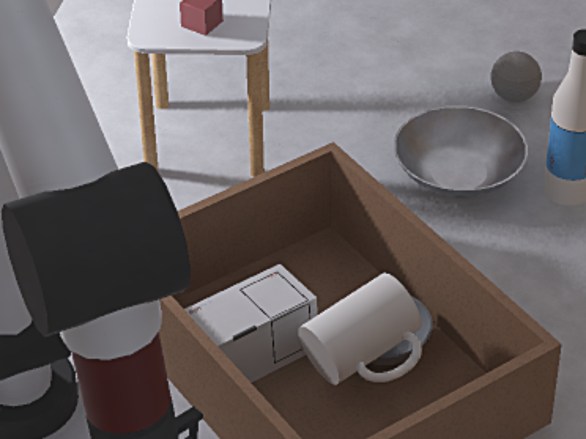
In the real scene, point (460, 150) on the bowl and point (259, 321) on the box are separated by 0.46 m, point to point.
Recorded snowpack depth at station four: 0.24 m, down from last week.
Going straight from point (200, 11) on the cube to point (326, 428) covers 0.52 m.
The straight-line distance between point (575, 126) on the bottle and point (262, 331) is 0.46 m.
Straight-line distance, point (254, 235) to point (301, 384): 0.21 m.
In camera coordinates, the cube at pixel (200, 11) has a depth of 1.95 m.
